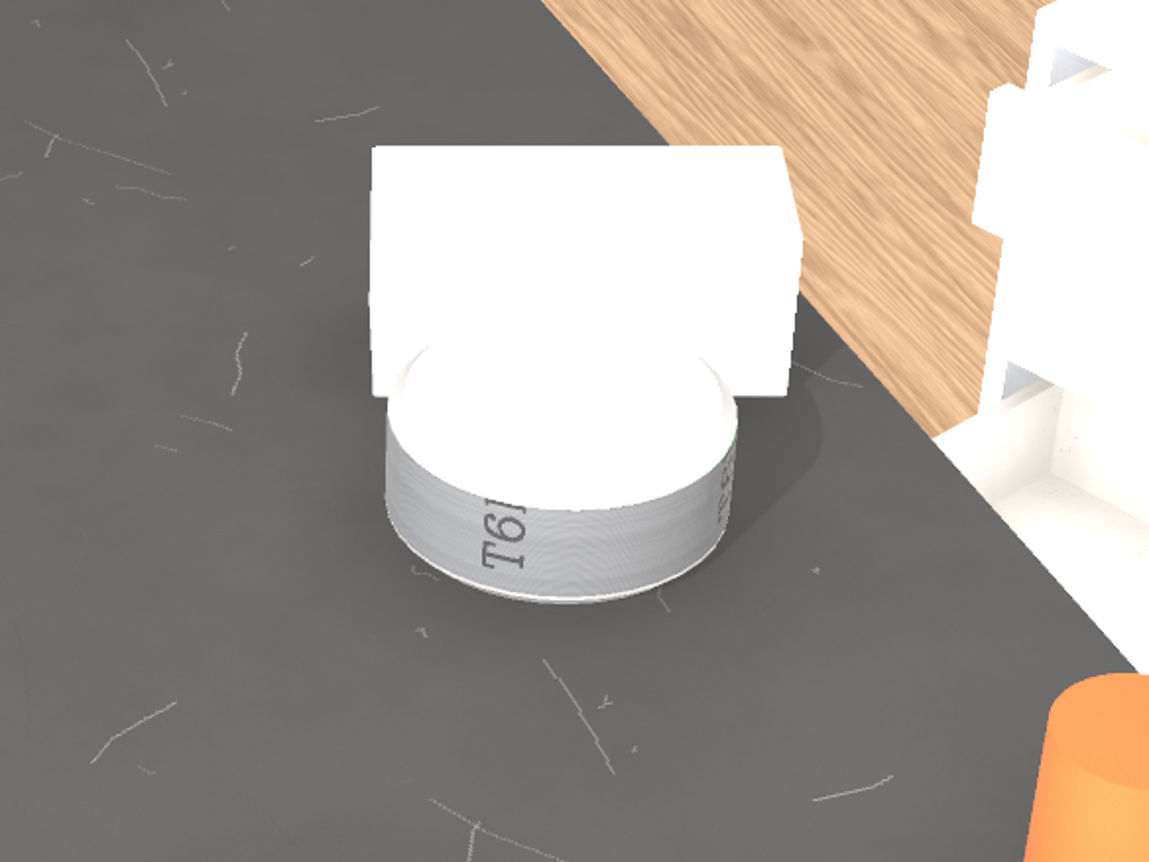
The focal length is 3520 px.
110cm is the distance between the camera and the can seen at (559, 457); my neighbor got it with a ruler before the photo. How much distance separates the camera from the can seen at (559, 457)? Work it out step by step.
Distance ≈ 110.0 cm (from the question)
No estimate is needed, so the answer is 110.0 cm.
